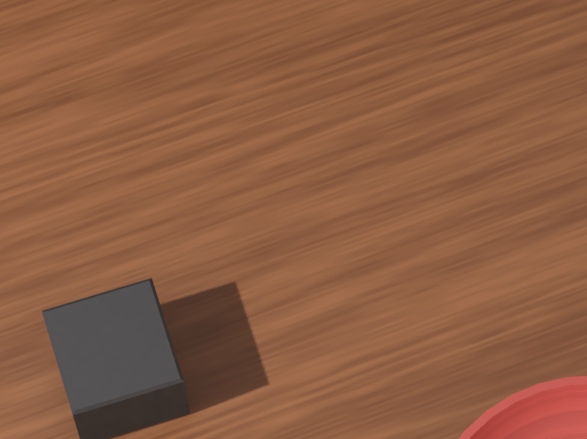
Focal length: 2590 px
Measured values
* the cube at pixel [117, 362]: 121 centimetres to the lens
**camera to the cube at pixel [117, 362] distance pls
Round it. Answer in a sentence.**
No need to estimate: it's 121 centimetres.

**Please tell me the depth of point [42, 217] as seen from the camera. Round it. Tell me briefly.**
130 centimetres.

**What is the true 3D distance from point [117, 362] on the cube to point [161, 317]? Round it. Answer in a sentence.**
It comes to 3 centimetres.

